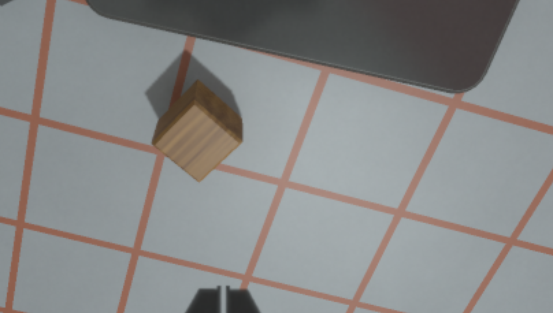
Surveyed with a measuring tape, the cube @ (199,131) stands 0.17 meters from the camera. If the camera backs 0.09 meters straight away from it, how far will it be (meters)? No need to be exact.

0.26 meters.

